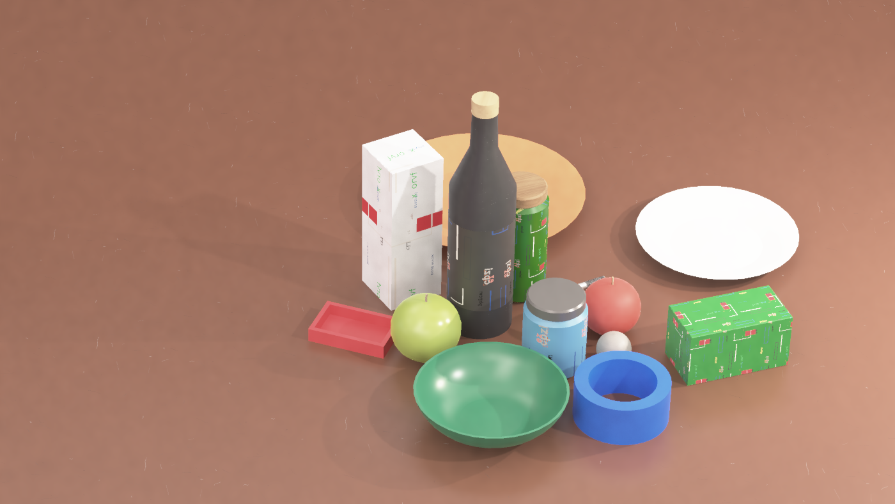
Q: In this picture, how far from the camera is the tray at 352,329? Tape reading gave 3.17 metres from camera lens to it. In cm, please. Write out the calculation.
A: Depth = 317.0 cm (given)
So the depth is 317.0 cm.
